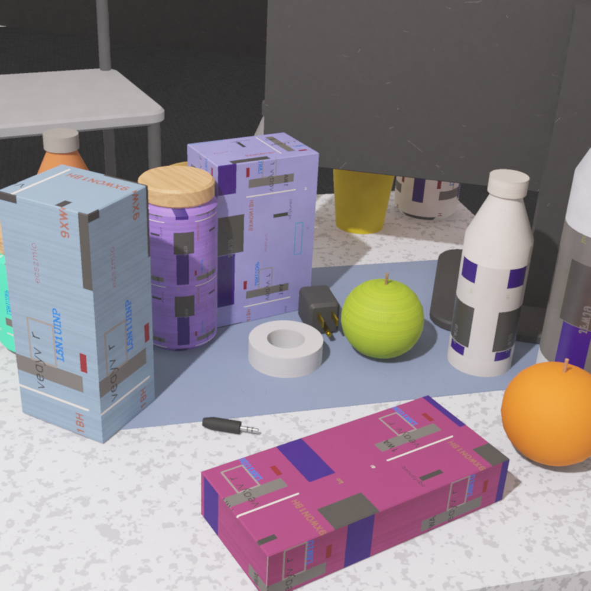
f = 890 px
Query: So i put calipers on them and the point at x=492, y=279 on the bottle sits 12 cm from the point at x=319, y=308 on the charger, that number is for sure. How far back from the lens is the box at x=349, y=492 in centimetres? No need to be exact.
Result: 42 cm
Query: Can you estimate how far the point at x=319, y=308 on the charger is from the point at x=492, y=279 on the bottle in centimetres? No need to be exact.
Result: 12 cm
